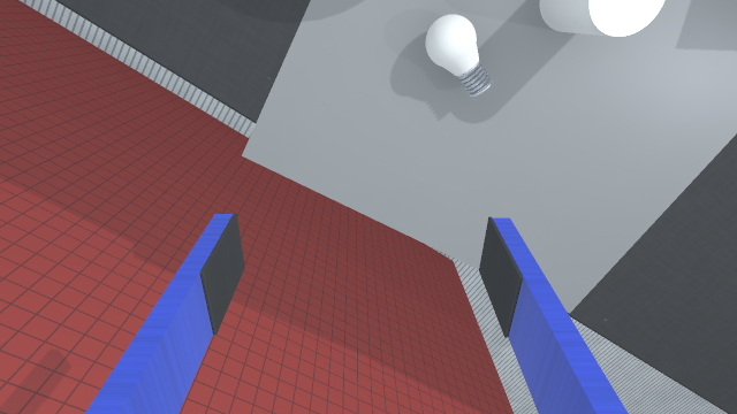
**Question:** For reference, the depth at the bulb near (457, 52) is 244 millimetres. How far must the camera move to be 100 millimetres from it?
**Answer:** 144 millimetres

